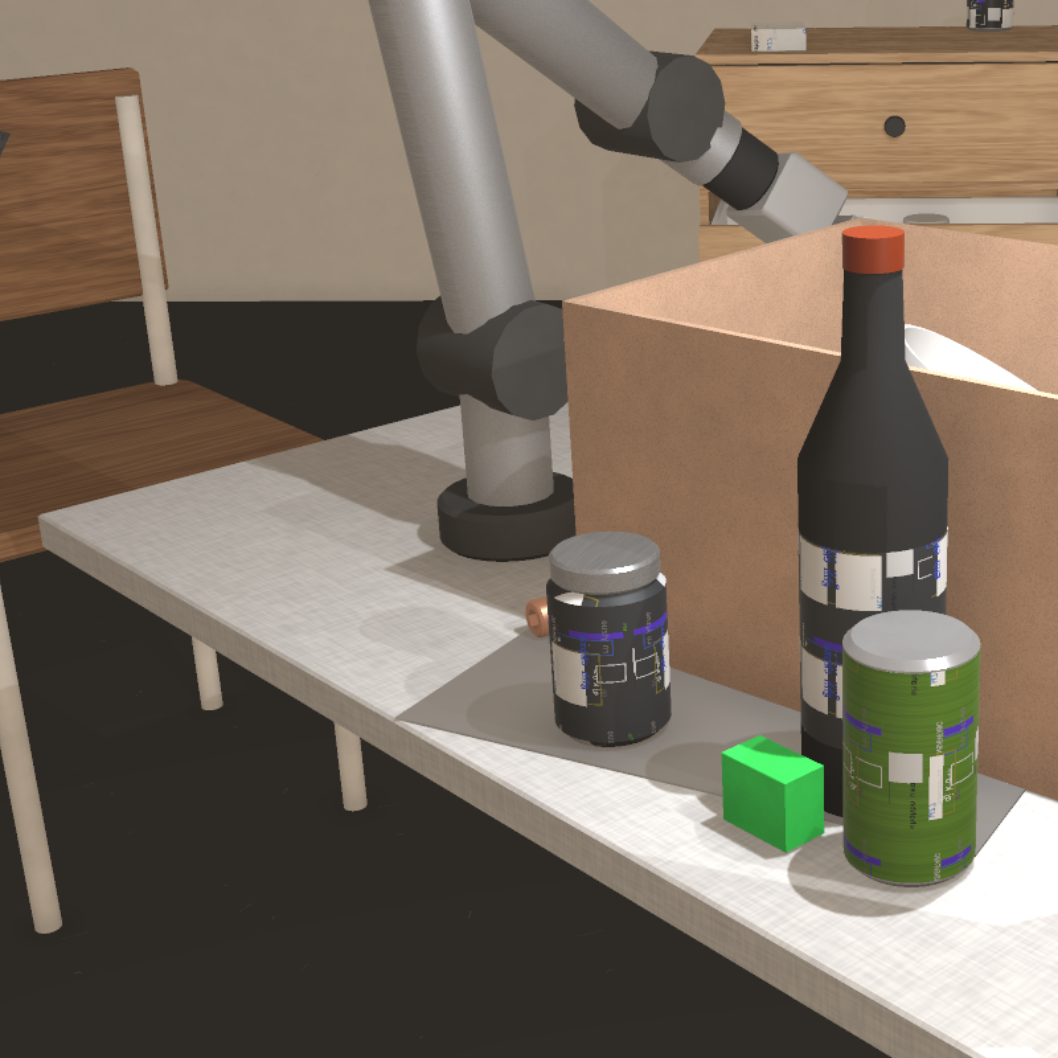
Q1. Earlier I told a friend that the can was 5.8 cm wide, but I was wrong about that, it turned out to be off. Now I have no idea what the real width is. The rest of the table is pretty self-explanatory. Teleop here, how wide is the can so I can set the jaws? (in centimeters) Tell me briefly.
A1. The span of the can from edge to edge is 6.4 cm.

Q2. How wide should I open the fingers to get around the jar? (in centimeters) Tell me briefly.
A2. The physical width of the jar comes out to 6.4 cm.

